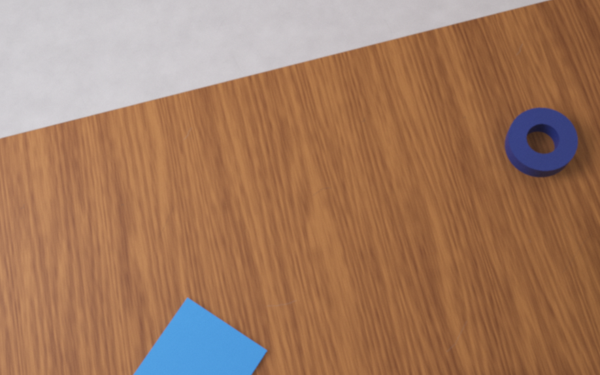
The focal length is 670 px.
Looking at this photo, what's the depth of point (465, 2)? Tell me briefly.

About 160cm.

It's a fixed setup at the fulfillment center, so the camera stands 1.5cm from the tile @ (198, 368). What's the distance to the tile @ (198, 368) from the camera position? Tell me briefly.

It looks closer to 63.2cm, so I'd double-check that 1.5cm.

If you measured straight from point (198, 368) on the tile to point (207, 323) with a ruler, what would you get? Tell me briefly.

I'd say 4.3cm.

